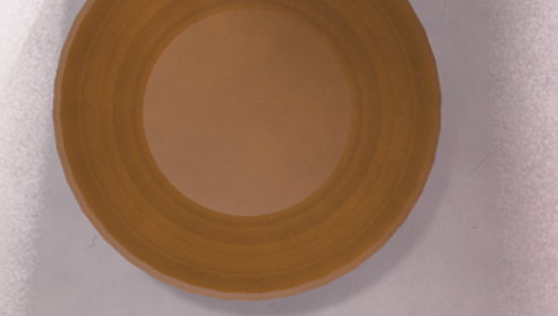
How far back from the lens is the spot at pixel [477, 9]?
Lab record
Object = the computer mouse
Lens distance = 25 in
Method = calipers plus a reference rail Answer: 17.7 in
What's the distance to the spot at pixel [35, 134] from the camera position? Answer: 17.3 in
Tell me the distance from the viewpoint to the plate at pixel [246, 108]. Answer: 17.3 in
